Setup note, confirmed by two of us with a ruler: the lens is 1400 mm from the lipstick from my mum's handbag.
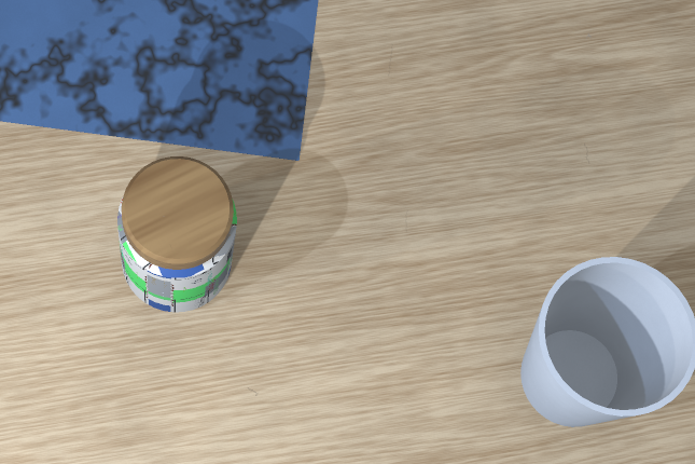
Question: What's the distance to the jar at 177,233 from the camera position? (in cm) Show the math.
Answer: Real size: about 5.7 cm
Edges: (119, 234), (235, 234)
Size in pixels = 235 - 119 = 116 px
Focal length: about 1660 px
Distance = focal length * real size / size in pixels = 1660 * 5.7 / 116 = 81.6 cm
